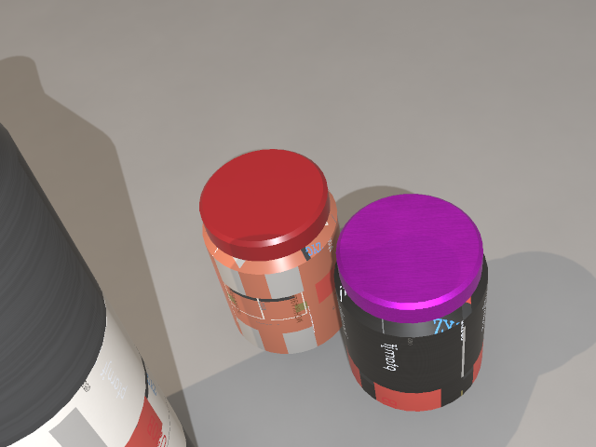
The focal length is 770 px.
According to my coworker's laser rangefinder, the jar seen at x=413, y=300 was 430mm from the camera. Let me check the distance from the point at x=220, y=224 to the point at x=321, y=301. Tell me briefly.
The 3D distance between the point at x=220, y=224 and the point at x=321, y=301 comes to 93mm.
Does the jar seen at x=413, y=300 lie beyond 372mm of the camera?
Yep
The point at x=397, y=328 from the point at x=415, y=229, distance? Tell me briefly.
Taking depth into account, the point at x=397, y=328 and the point at x=415, y=229 are 60mm apart.
